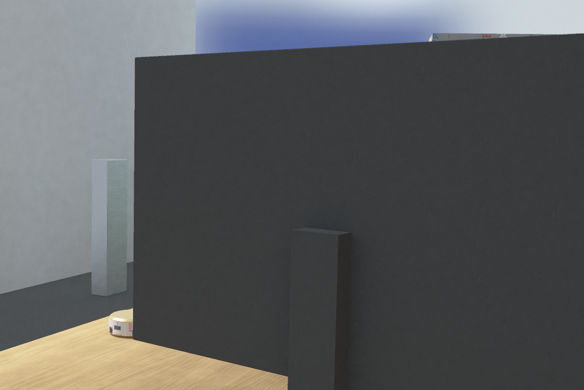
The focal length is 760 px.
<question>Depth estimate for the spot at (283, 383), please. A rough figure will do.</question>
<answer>Roughly 1.15 metres from the viewpoint.</answer>
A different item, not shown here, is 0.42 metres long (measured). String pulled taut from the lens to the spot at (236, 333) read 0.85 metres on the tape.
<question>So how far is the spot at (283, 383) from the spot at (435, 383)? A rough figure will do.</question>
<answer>I get 0.48 metres.</answer>
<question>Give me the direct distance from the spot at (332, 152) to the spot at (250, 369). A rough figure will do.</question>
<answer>It comes to 0.57 metres.</answer>
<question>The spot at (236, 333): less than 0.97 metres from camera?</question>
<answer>yep</answer>
